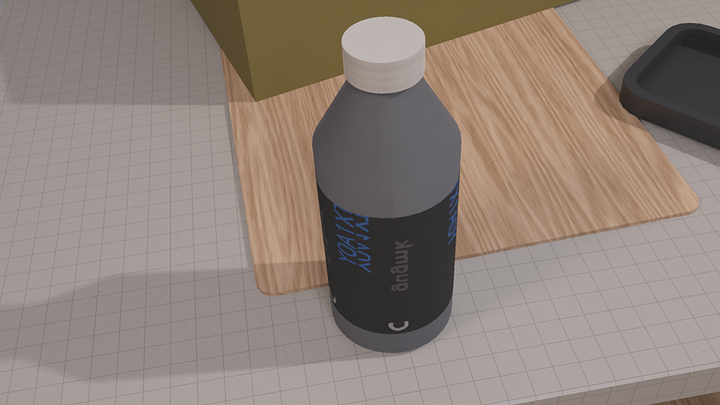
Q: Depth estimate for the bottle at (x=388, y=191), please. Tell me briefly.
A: 0.29 m from the camera.
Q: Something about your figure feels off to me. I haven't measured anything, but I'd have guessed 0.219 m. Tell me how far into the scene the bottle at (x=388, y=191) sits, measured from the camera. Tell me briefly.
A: The bottle at (x=388, y=191) sits about 0.29 m away.
